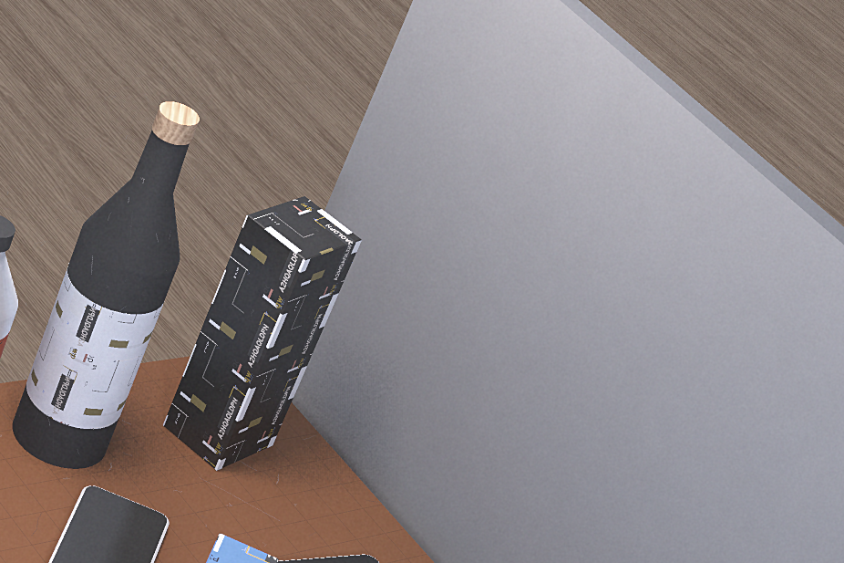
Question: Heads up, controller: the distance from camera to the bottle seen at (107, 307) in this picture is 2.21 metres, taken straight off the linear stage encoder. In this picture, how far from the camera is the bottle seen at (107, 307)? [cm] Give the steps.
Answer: Depth = 221.0 cm (from the question)
Answer: 221.0 cm
